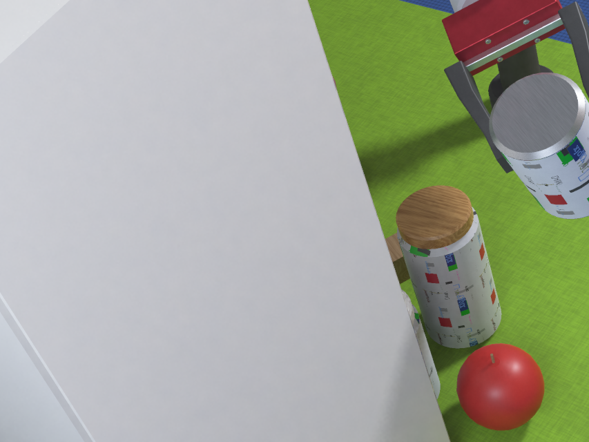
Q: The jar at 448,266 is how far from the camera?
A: 114.4 cm
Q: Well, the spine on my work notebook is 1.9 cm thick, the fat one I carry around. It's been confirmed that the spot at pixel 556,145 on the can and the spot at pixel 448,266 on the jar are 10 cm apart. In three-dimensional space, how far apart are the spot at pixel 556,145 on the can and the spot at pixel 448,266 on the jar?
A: 10 cm
